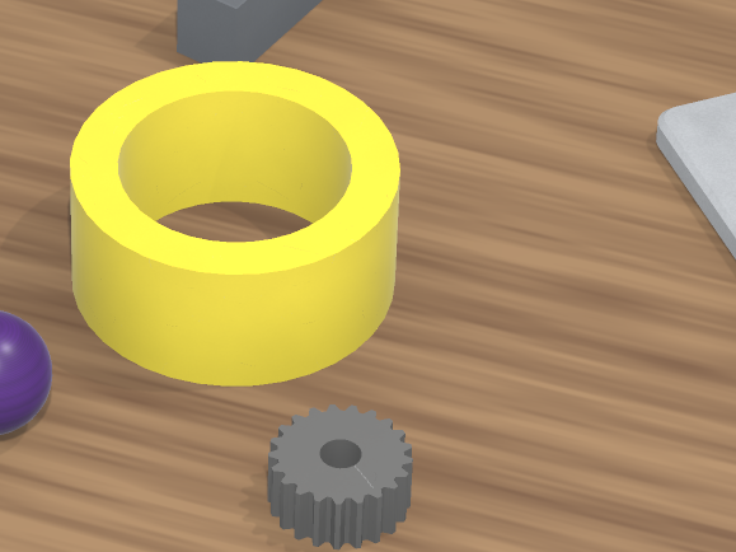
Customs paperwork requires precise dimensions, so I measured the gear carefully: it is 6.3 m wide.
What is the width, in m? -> I think there's been a mix-up: it looks like 0.04 m, not 6.3 m.
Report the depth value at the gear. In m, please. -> About 1.42 m.
